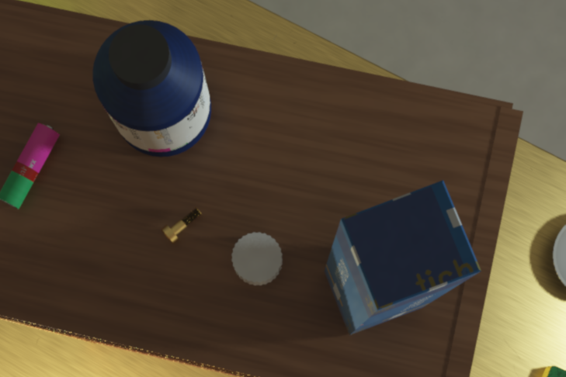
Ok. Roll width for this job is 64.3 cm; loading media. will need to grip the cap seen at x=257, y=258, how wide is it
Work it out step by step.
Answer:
Depth ≈ 66.8 cm
Opposite edges: (232, 258), (282, 258)
Size in the image = 282 - 232 = 50 px
Focal length ≈ 1200 px
Real size = depth × size in the image / focal length = 66.8 × 50 / 1200 = 2.8 cm
